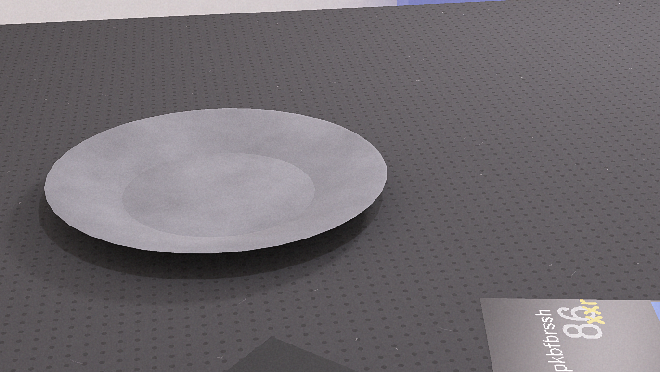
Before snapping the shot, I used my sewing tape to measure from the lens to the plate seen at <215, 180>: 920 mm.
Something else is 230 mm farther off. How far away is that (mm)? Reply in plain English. That comes to 1150 mm.
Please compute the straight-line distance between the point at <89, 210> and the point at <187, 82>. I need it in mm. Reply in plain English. 345 mm
